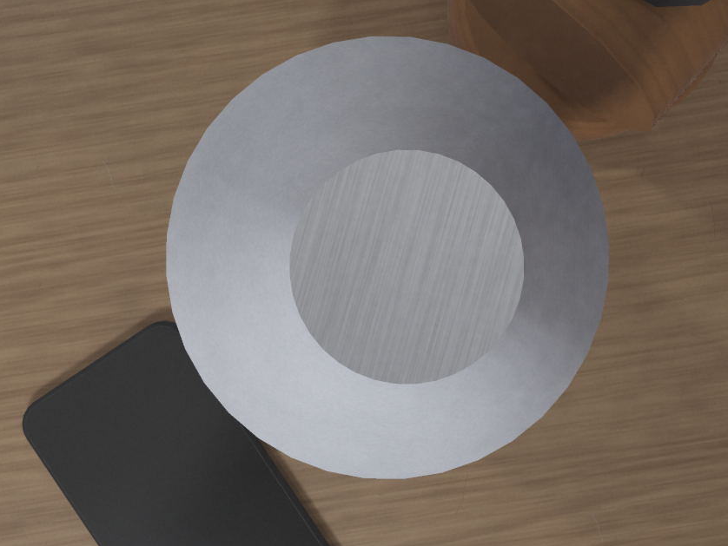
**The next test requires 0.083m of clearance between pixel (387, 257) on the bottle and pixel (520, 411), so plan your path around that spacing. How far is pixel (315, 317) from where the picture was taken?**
0.142m

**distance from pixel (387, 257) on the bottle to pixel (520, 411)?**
0.079m

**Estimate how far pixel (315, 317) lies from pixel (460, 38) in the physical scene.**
0.296m

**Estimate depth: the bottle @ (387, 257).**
0.142m

